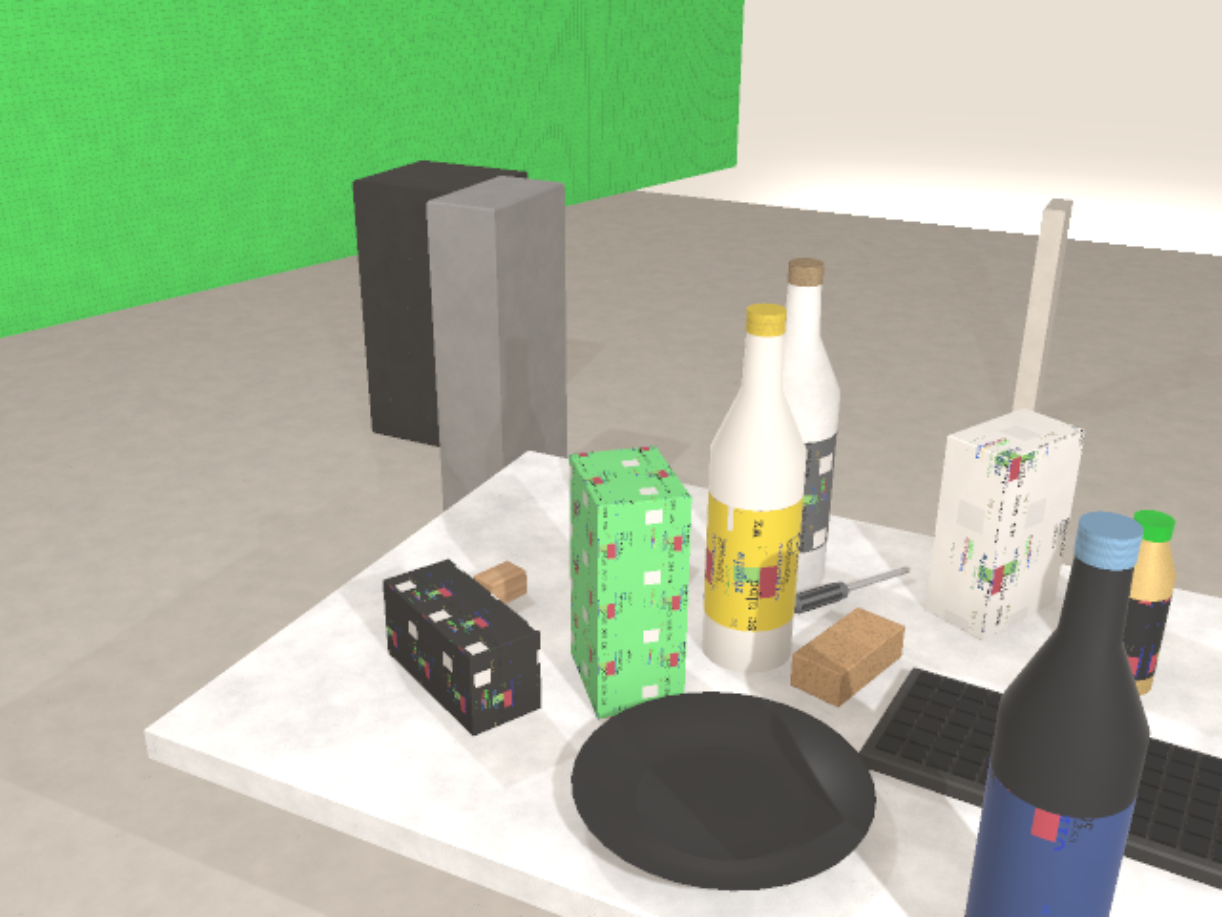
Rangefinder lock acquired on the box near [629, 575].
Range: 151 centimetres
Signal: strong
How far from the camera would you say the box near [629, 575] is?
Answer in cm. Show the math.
Depth = 151.0 cm (your figure)
No estimate is needed, so the answer is 151.0 cm.
